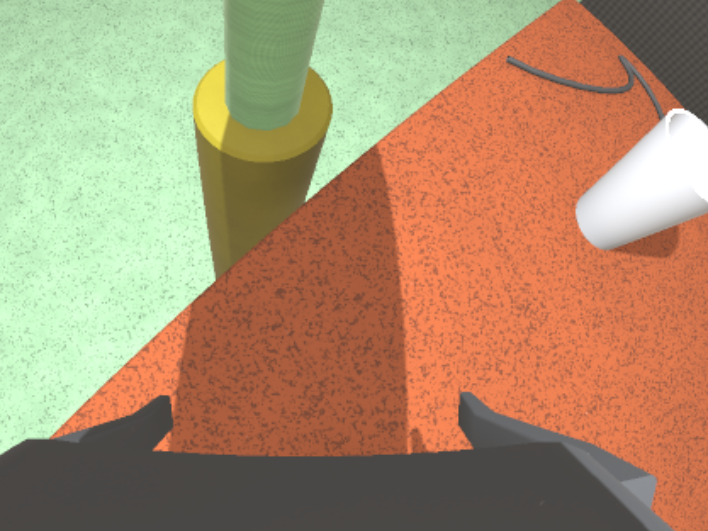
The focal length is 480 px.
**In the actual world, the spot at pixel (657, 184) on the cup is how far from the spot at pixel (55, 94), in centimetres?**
118.7 cm

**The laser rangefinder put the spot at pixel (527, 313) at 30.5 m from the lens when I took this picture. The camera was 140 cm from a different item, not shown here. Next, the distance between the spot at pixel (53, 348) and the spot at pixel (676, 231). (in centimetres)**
98.2 cm

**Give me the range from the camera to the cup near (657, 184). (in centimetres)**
25.2 cm

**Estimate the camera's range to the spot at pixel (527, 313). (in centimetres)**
About 30.5 cm, going by the photo. Is 30.5 m a typo?

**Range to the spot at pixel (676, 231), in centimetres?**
37 cm

